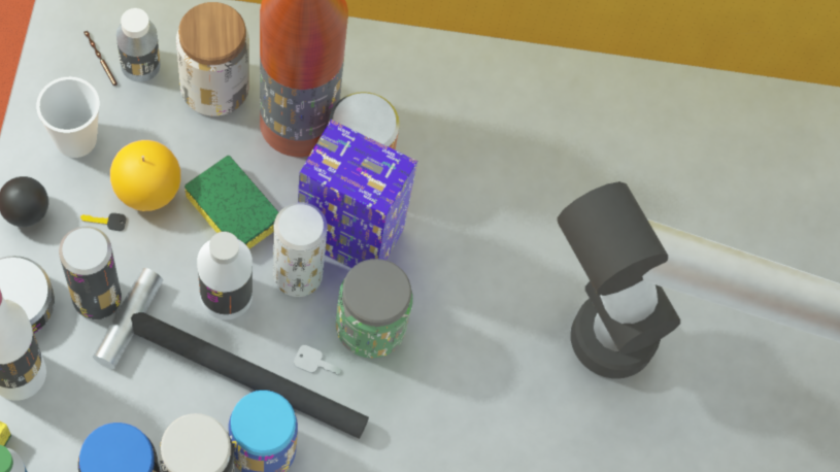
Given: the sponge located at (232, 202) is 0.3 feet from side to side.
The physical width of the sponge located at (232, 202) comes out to 0.3 feet.
